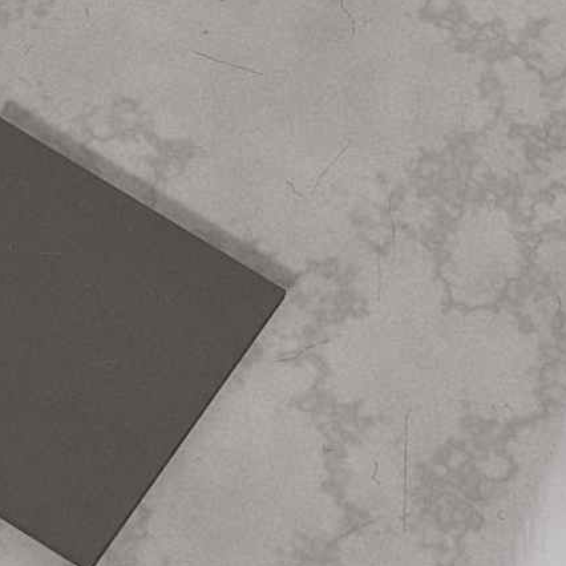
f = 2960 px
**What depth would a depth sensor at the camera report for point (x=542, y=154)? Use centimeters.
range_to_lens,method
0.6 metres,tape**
60 cm

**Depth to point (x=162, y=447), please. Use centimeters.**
Around 56.3 cm

